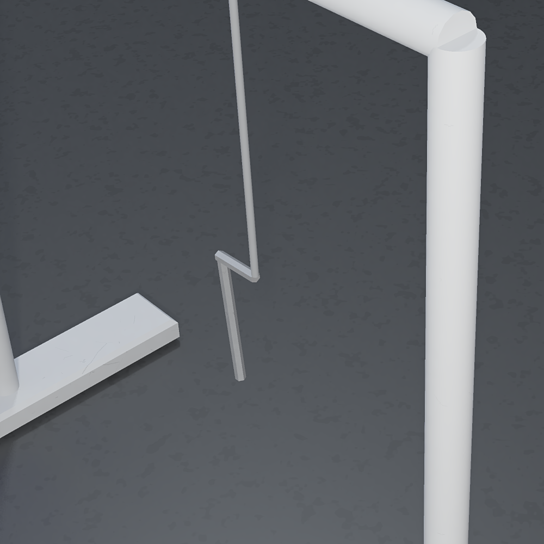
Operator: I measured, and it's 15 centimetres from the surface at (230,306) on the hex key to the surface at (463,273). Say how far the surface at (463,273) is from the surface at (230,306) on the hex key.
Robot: It comes to 15 centimetres.
